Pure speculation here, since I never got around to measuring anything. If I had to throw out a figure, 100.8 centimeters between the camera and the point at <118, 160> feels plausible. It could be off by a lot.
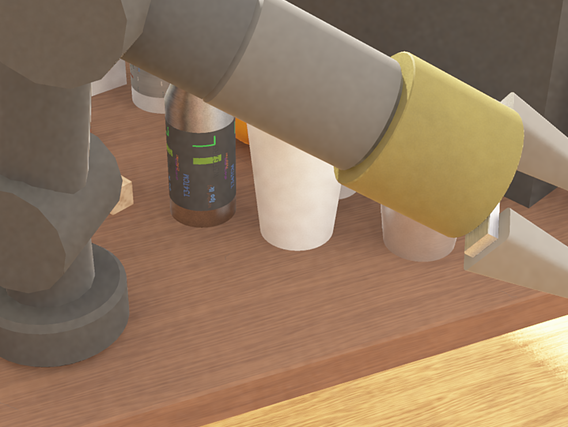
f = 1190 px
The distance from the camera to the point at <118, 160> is 93.7 centimeters.
